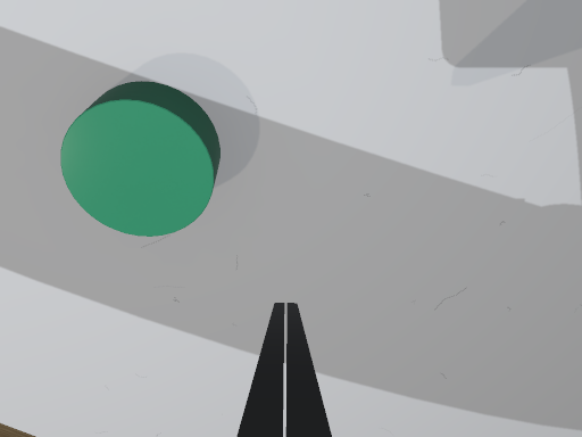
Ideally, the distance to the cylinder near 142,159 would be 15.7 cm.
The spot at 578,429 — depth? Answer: Roughly 27.2 cm.
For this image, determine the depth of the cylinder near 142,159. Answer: Roughly 15.6 cm.
